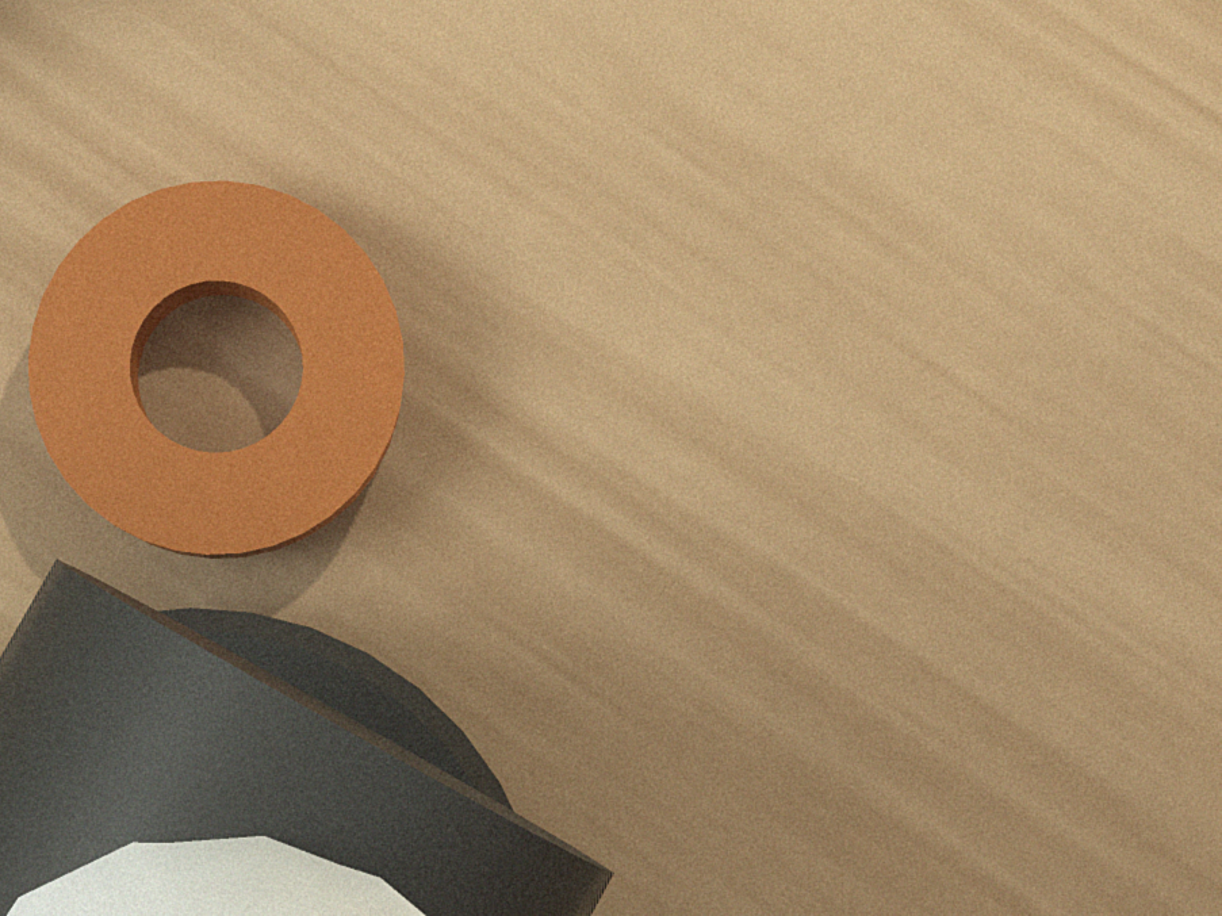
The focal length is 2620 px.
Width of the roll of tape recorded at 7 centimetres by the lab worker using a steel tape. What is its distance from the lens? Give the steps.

Actual size = 7.0 cm (given)
Edges: (48, 284), (385, 452)
Apparent size = √((385 − 48)² + (452 − 284)²) = 377 px
Depth = focal length × actual size ÷ apparent size = 2620 × 7.0 ÷ 377 = 48.6 cm
